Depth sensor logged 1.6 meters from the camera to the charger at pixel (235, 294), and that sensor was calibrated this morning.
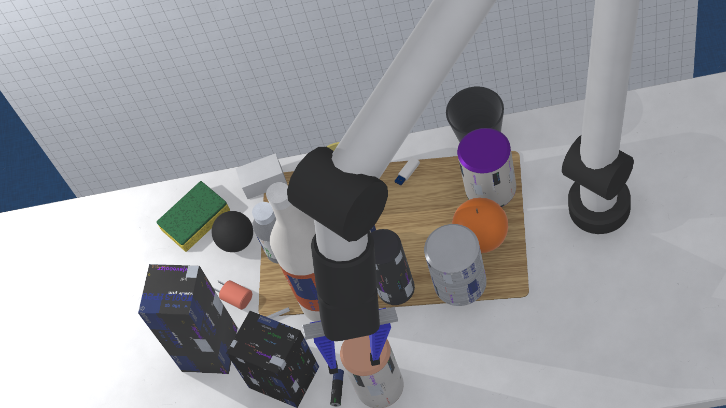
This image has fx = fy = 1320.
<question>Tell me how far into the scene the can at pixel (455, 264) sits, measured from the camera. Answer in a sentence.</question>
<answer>That's 1.48 meters.</answer>
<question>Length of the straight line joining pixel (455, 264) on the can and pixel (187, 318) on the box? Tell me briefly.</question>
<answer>0.3 meters</answer>
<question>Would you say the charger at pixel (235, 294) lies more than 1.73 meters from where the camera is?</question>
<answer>no</answer>
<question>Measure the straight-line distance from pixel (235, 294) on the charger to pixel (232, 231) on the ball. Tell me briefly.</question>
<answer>0.08 meters</answer>
